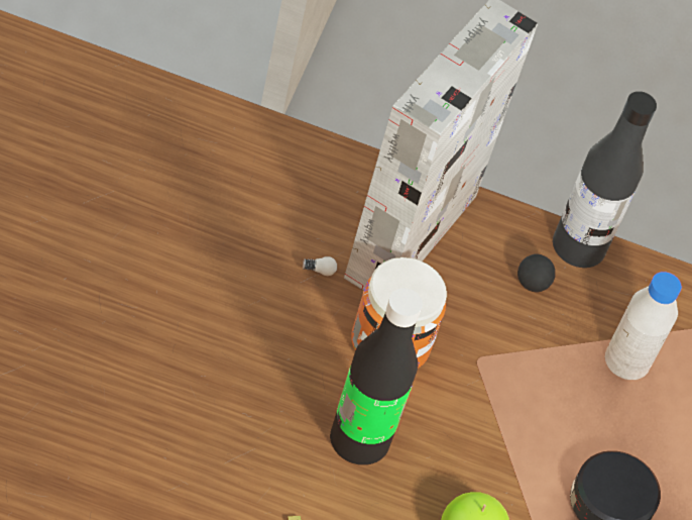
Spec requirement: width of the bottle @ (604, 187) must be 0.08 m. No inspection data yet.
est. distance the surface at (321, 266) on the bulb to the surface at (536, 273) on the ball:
0.22 m
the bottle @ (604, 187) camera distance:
2 m
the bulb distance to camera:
2.01 m
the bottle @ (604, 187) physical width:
0.06 m
